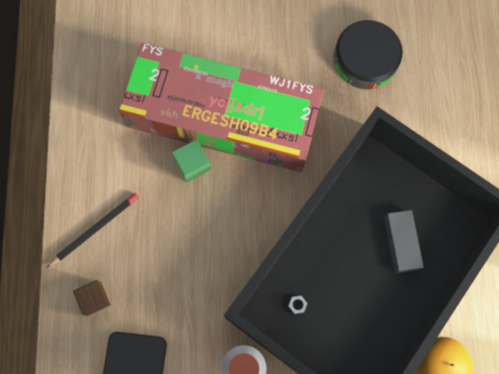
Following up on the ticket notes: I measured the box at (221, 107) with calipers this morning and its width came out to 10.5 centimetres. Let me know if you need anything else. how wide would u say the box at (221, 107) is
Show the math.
Physical size = 10.5 cm, as given
So the width is 10.5 cm.
